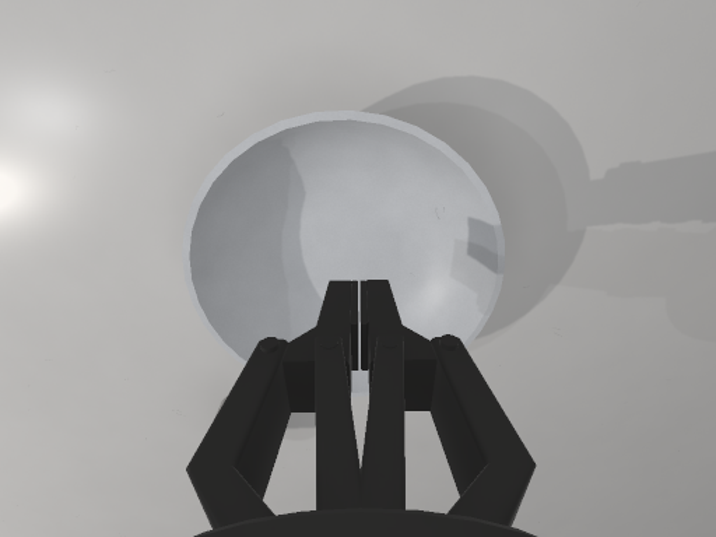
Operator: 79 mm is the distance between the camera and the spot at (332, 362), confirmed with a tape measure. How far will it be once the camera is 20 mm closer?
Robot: 59 mm
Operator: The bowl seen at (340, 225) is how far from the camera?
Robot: 168 mm
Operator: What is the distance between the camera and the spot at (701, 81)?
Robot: 146 mm
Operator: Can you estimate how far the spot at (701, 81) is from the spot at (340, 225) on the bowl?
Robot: 168 mm
